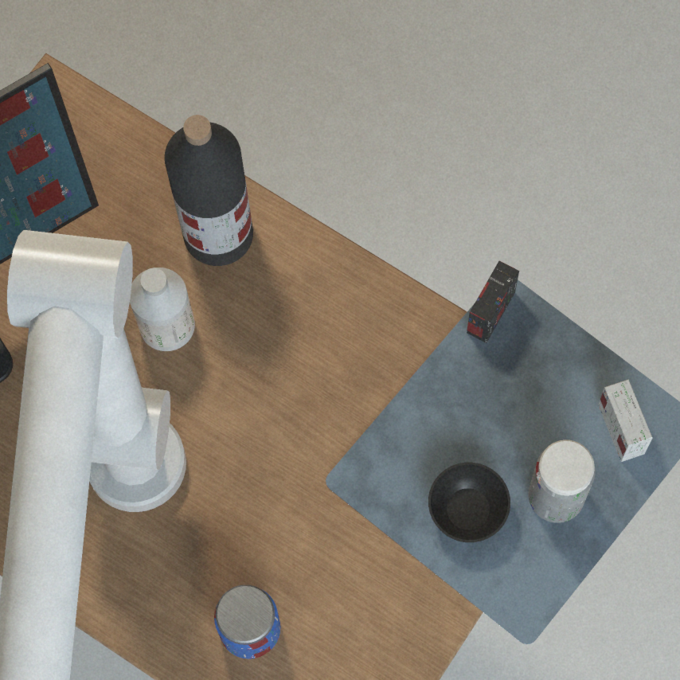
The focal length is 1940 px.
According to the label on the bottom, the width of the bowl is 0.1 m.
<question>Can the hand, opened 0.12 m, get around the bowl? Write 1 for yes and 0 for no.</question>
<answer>1</answer>
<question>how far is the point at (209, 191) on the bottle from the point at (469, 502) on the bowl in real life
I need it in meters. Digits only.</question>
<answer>0.5</answer>
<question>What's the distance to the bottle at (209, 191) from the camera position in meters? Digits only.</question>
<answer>2.28</answer>
